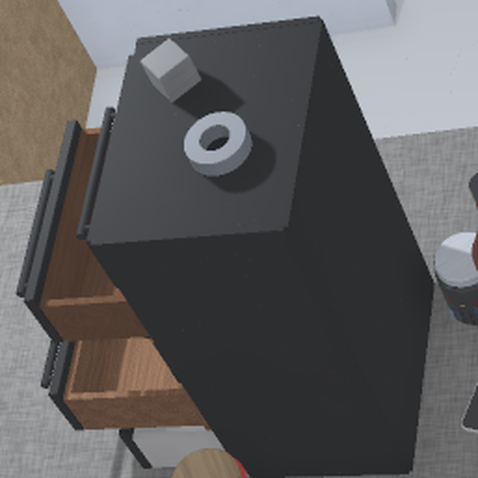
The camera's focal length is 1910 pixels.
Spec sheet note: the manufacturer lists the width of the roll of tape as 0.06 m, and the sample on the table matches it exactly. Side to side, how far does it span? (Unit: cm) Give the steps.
Physical size ~ 6.0 cm, as given
There's nothing to calculate: the width is 6.0 cm.
